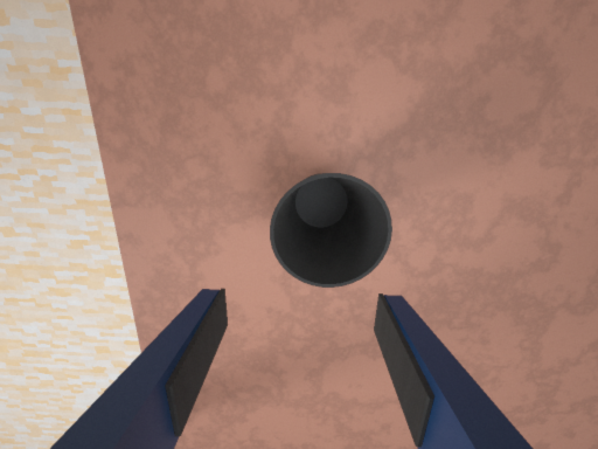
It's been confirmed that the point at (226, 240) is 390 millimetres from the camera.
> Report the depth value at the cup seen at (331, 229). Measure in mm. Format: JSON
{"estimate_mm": 363}
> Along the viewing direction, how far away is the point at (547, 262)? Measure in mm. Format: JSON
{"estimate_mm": 394}
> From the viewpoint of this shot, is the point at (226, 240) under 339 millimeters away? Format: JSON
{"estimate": false}
